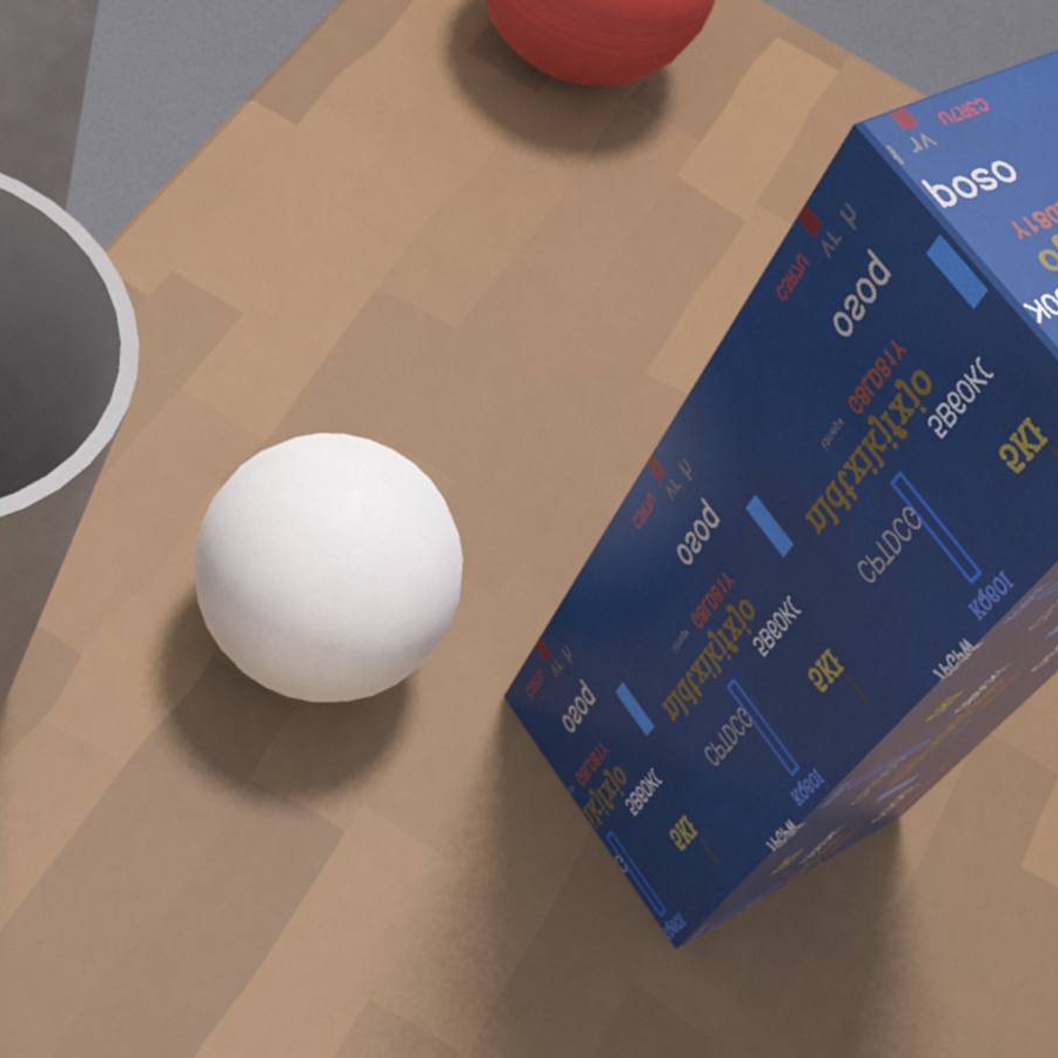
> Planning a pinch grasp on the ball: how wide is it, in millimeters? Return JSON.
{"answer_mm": 55}
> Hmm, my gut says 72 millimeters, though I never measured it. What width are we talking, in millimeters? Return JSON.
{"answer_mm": 55}
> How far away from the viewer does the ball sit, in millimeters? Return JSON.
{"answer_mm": 400}
